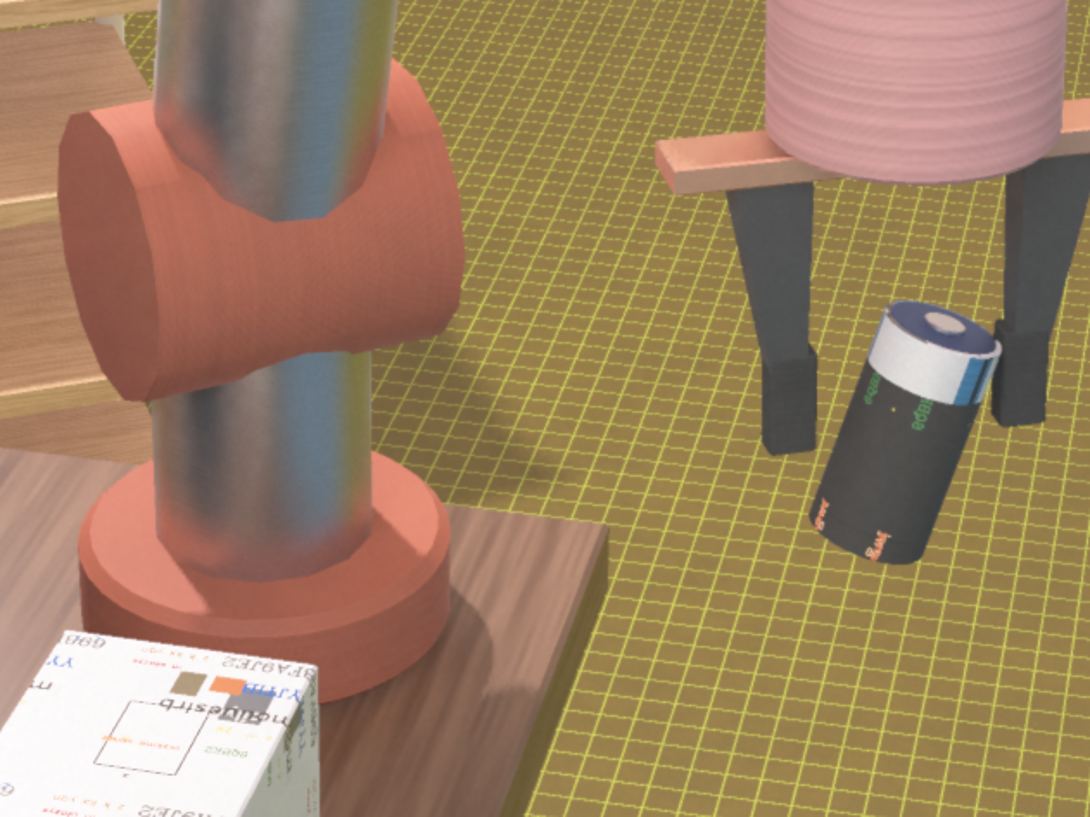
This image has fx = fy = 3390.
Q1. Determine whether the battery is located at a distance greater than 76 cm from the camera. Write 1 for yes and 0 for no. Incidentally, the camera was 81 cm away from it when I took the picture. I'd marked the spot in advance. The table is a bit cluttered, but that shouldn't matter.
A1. 1

